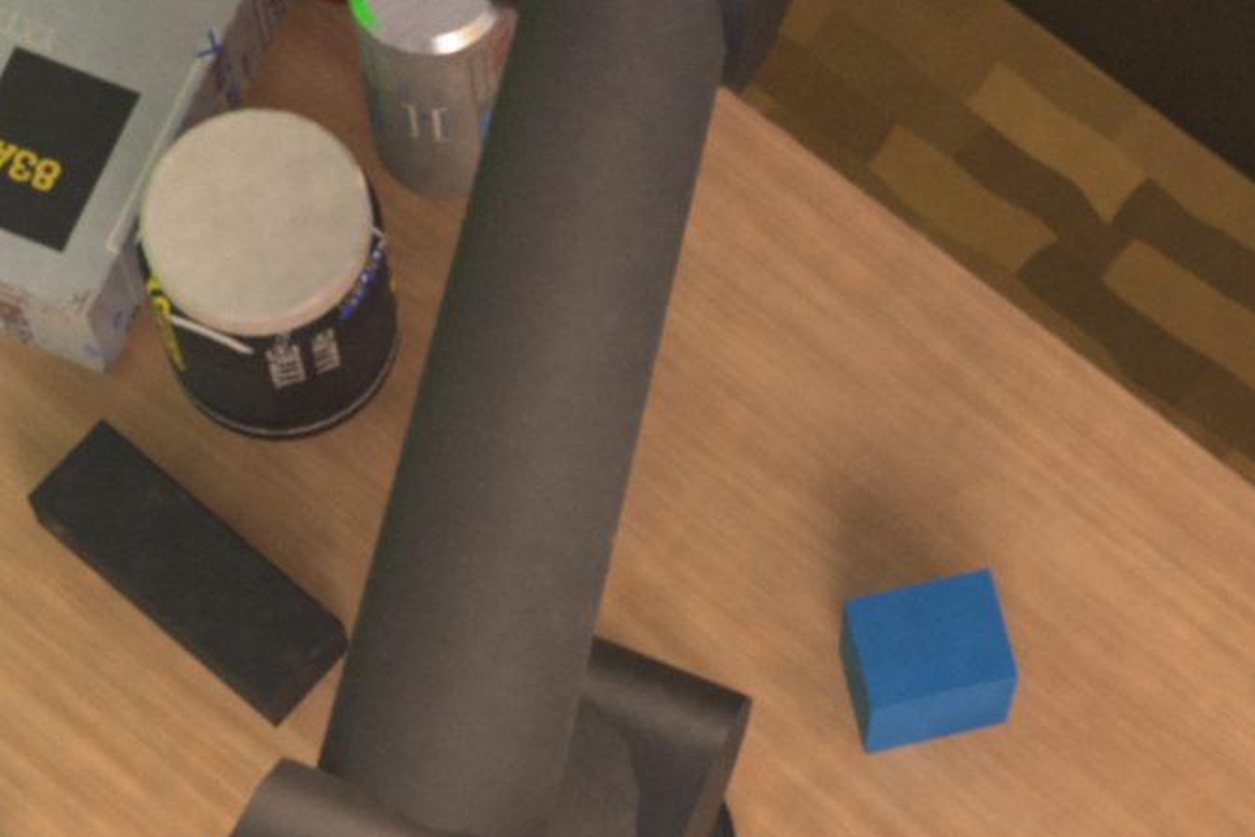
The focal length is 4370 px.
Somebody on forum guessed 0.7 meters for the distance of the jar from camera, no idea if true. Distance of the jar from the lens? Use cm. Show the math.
Physical size ≈ 7.7 cm
Edges: (151, 298), (387, 251)
Size in pixels = √((387 − 151)² + (298 − 251)²) = 241 px
Depth = focal length × physical size ÷ size in pixels = 4370 × 7.7 ÷ 241 = 139.6 cm
